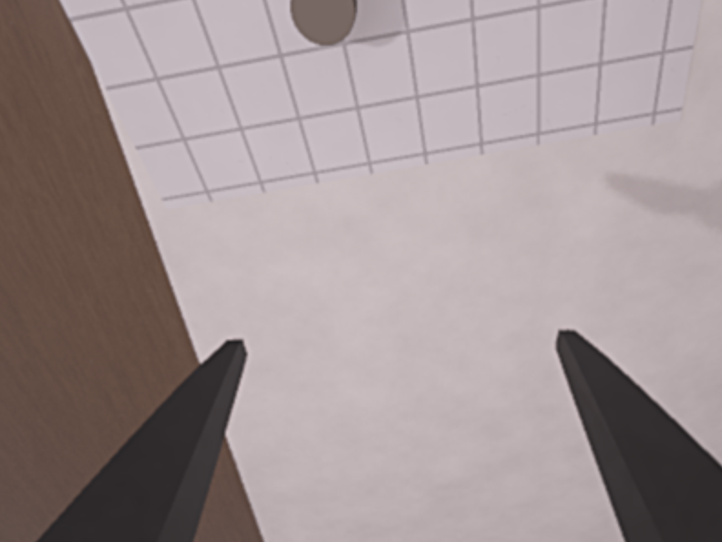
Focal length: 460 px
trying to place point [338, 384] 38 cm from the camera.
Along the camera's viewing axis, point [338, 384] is 49 cm out.
